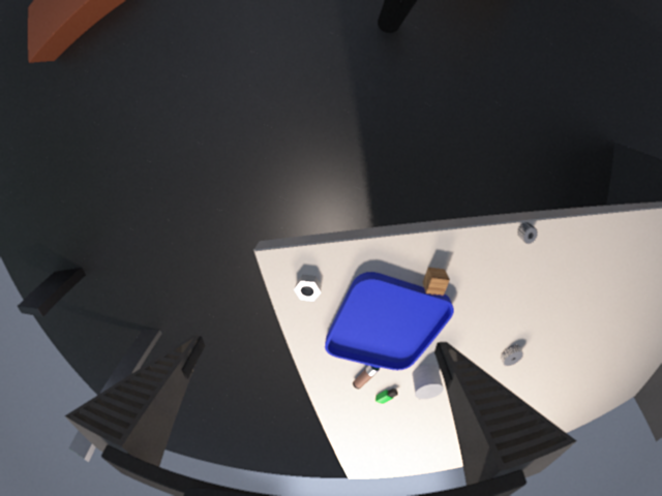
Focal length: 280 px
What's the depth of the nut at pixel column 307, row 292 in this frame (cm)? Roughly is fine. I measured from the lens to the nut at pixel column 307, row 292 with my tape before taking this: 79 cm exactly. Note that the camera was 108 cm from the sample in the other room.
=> 79
